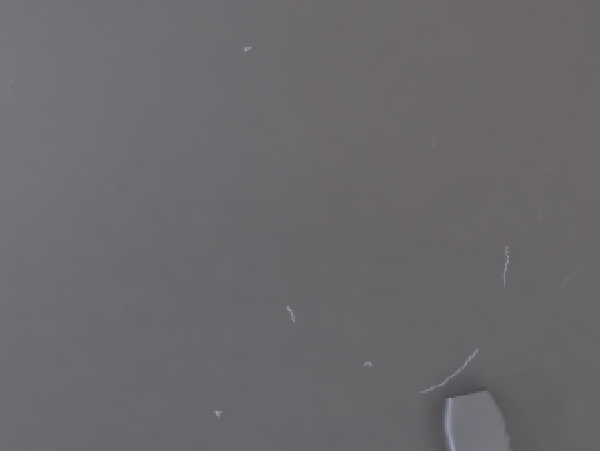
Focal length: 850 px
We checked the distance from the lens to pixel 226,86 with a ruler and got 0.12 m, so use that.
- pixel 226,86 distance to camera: 0.12 m.
